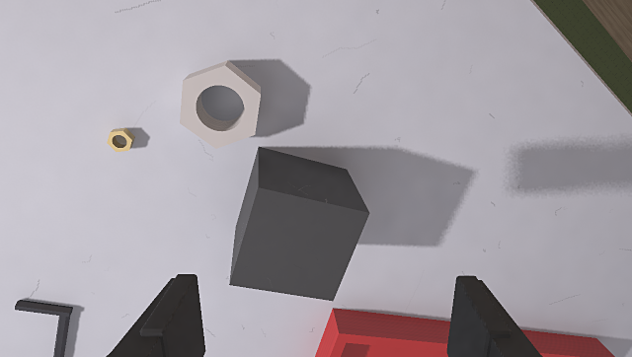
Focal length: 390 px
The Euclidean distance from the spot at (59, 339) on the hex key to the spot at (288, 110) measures 18.1 centimetres.
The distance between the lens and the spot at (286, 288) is 17.3 centimetres.
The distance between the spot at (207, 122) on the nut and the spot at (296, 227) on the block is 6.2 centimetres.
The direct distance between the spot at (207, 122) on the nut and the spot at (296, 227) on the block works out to 6.2 centimetres.
